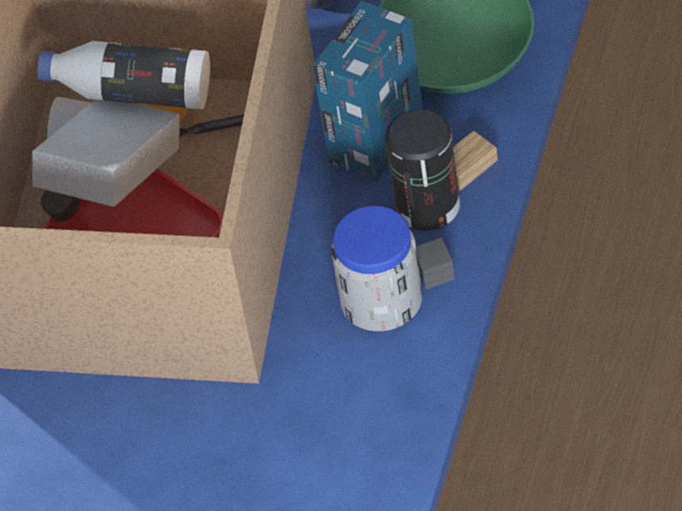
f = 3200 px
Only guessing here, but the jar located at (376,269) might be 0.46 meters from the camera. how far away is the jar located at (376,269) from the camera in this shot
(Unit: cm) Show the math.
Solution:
Actual size ≈ 8.1 cm
Edges: (335, 274), (417, 262)
Apparent size = √((417 - 335)² + (274 - 262)²) = 83 px
Distance from the camera = focal length × actual size / apparent size = 3200 × 8.1 / 83 = 312.3 cm
